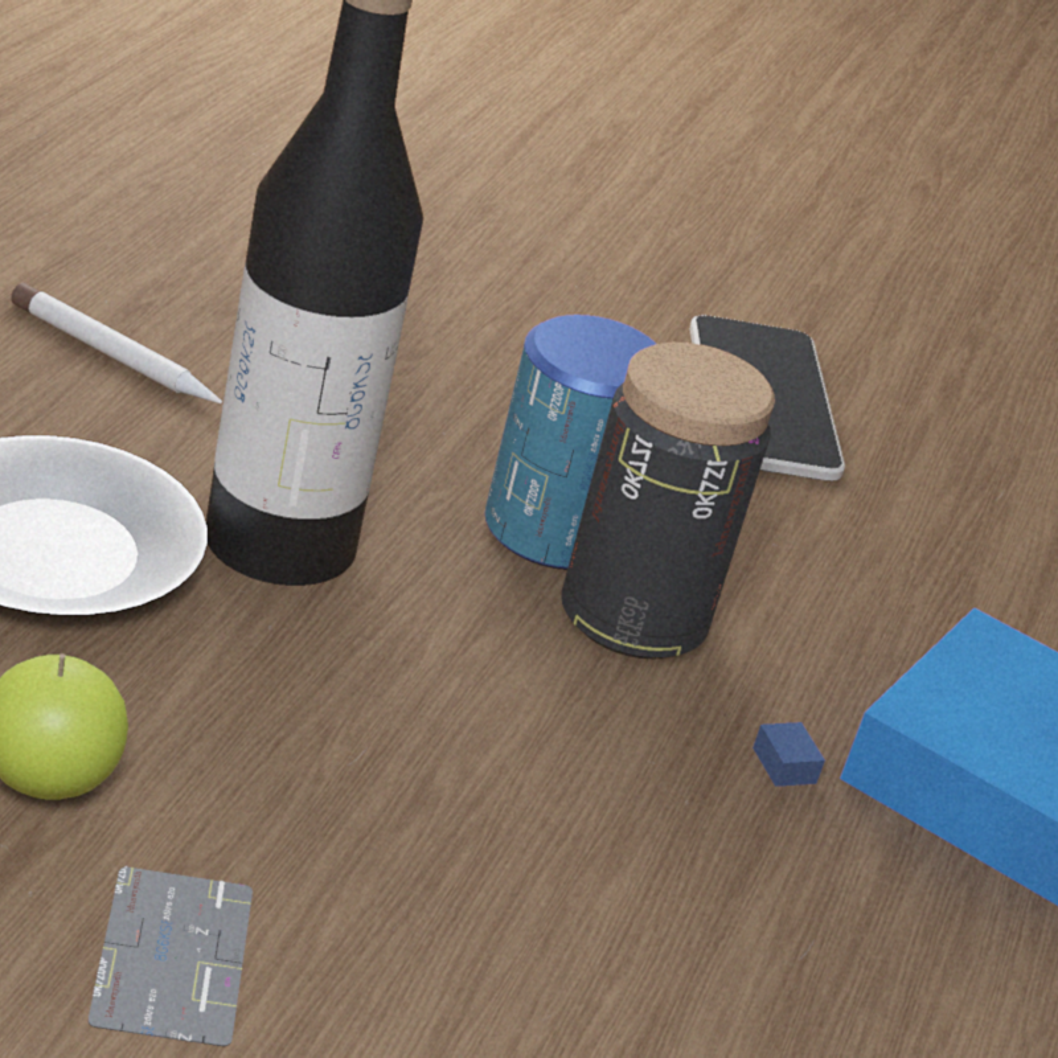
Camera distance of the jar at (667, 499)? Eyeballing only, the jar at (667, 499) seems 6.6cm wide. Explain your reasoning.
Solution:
Actual size ≈ 7.3 cm
Edges: (591, 479), (742, 522)
Size in pixels = √((742 - 591)² + (522 - 479)²) = 157 px
Focal length ≈ 2270 px
Distance = focal length × actual size / size in pixels = 2270 × 7.3 / 157 = 105.5 cm
